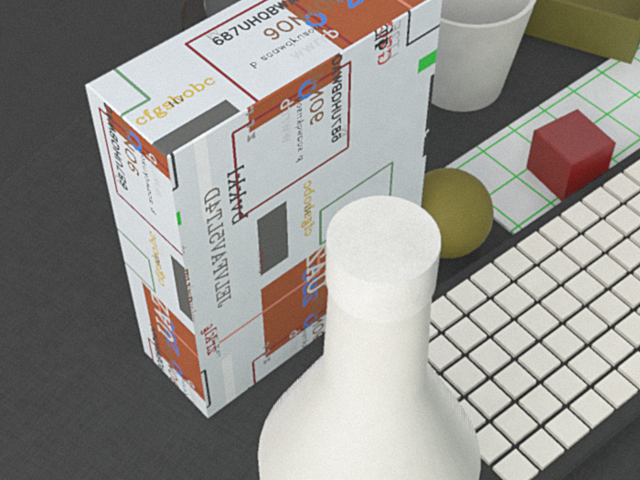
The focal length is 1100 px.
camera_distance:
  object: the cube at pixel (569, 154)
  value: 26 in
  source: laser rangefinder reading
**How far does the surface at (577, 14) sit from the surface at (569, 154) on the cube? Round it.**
6 in

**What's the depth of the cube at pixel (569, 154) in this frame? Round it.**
26 in

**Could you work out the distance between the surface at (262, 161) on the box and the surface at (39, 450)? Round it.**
8 in

